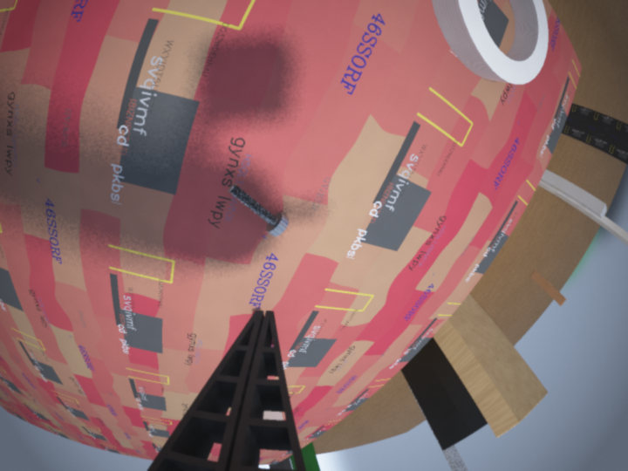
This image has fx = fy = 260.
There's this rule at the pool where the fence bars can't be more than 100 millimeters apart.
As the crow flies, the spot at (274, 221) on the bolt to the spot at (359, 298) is 115 millimeters.
